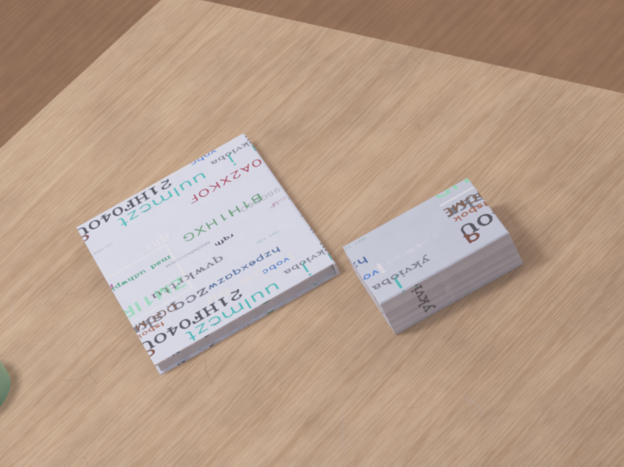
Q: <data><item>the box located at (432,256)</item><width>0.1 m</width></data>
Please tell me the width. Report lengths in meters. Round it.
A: 0.1
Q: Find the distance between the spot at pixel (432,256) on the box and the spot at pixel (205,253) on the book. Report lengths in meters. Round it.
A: 0.2
